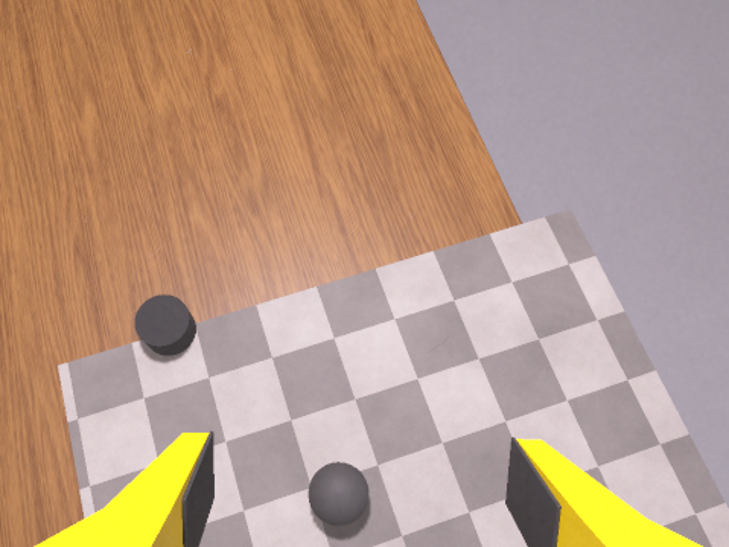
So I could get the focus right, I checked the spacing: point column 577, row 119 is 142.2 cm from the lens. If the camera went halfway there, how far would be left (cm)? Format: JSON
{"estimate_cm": 71.1}
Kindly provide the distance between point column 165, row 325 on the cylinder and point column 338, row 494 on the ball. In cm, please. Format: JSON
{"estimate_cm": 16.8}
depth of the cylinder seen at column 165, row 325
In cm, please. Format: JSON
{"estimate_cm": 43.3}
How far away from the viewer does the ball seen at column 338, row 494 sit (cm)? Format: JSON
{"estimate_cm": 38.2}
